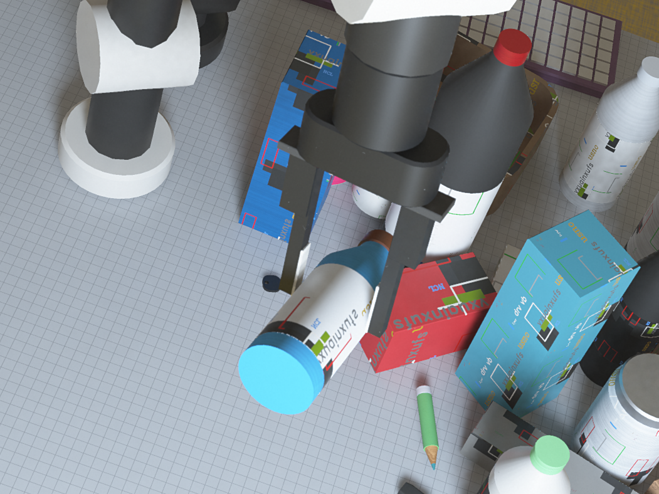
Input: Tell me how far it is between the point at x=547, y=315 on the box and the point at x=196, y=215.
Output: 385 mm
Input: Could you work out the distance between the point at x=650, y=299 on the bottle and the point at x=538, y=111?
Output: 348 mm
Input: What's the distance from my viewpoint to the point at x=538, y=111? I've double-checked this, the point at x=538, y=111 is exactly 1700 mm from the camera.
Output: 1700 mm
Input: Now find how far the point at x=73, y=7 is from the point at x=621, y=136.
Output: 579 mm
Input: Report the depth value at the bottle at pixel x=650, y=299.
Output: 1428 mm
